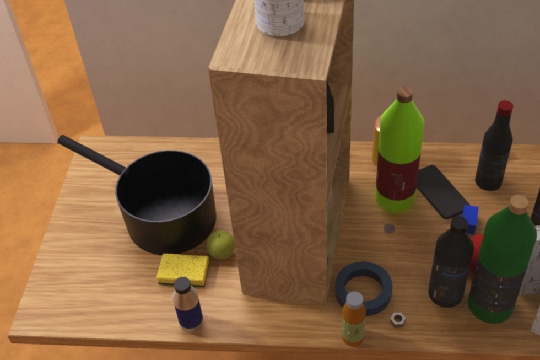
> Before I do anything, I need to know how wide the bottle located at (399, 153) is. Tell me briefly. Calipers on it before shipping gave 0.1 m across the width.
The width of the bottle located at (399, 153) is 0.1 m.
